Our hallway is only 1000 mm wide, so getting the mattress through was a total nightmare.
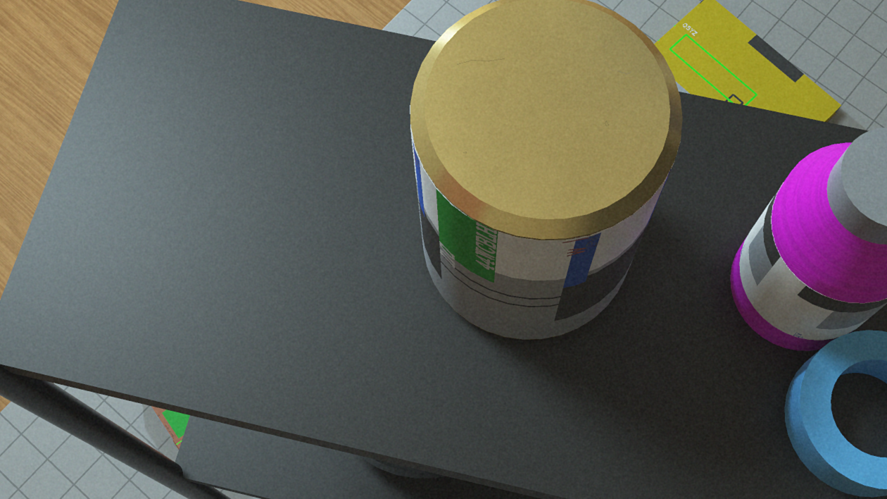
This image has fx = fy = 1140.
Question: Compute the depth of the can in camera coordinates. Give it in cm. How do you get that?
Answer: True size ≈ 7.1 cm
Edge pixels: (410, 111), (651, 214)
Apparent size = √((651 − 410)² + (214 − 111)²) = 262 px
Depth = focal length × true size ÷ apparent size = 1140 × 7.1 ÷ 262 = 30.9 cm
